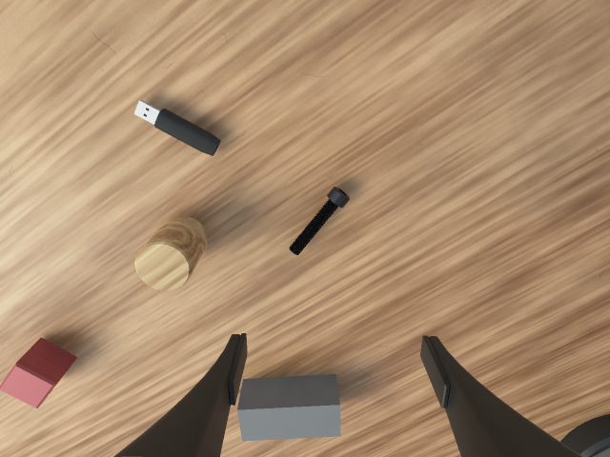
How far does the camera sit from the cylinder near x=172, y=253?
The cylinder near x=172, y=253 sits 202 millimeters from the camera.
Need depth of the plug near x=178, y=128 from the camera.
The plug near x=178, y=128 has a depth from the camera of 208 millimeters.
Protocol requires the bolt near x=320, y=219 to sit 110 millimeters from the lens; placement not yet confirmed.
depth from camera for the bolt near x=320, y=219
The bolt near x=320, y=219 has a depth from the camera of 231 millimeters.
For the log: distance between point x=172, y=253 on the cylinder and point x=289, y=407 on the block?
Measured point to point, point x=172, y=253 on the cylinder and point x=289, y=407 on the block are 137 millimeters apart.
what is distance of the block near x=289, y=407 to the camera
The camera is separated from the block near x=289, y=407 by 261 millimeters.
